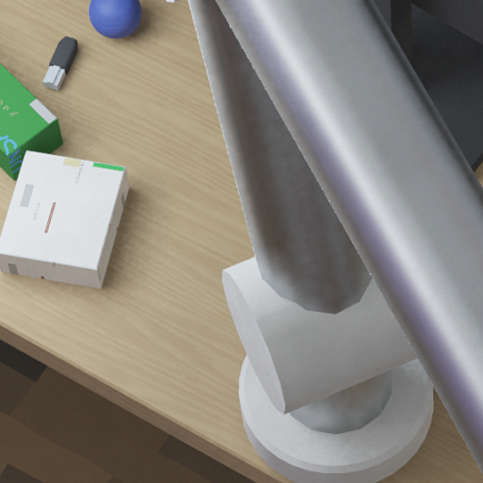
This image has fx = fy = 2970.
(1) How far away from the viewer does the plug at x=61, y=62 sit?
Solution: 2.21 meters
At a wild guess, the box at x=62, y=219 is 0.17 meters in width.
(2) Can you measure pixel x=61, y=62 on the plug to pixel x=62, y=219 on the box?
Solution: 0.15 meters
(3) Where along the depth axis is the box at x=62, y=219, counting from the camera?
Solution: 2.13 meters
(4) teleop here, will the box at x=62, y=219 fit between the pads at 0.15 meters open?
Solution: Yes
